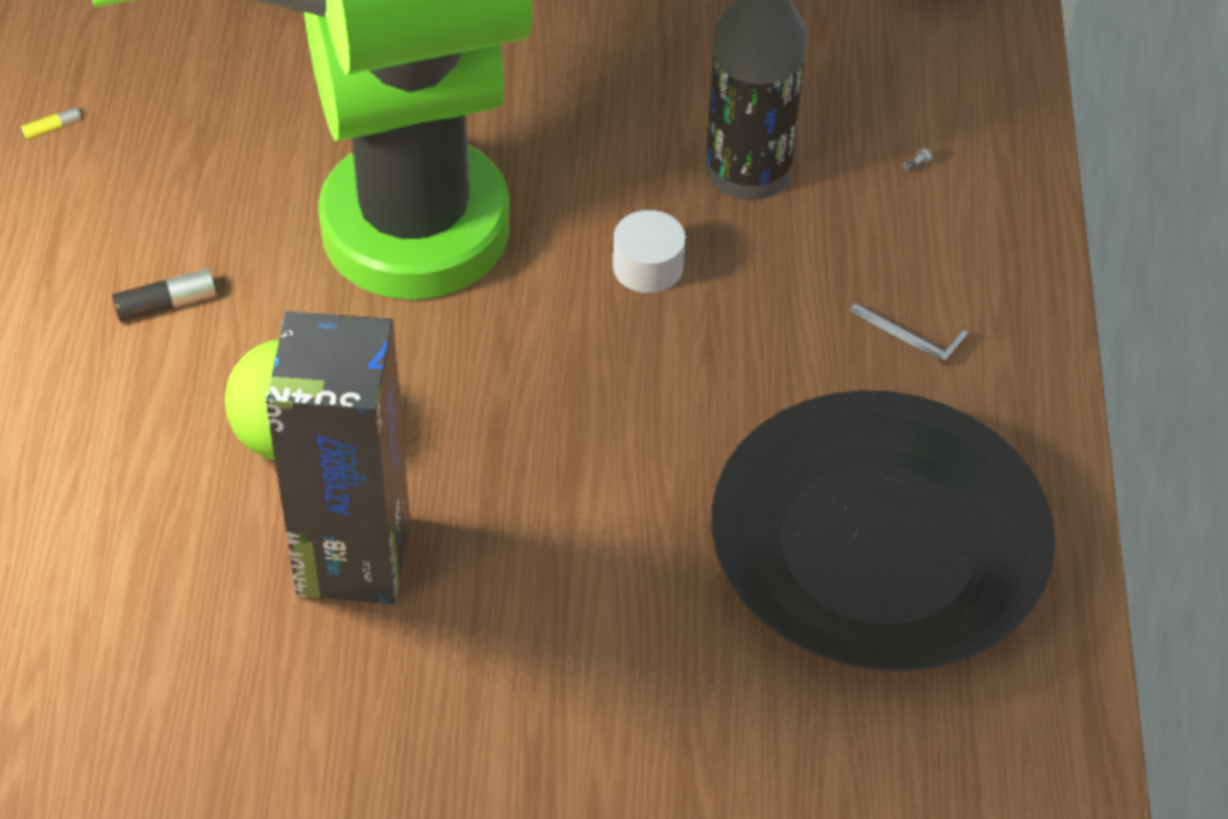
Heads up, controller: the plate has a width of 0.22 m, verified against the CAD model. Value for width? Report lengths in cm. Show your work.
Real span ≈ 22.0 cm (your figure)
There's nothing to calculate: the width is 22.0 cm.
